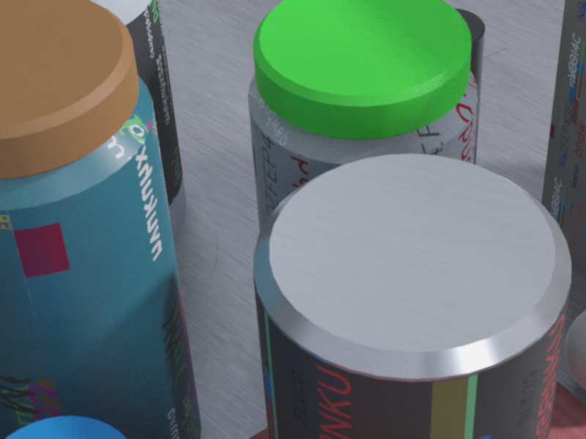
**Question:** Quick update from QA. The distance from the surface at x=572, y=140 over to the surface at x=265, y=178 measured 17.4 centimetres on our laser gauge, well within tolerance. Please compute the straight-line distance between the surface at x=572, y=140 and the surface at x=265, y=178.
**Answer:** 17.4 centimetres

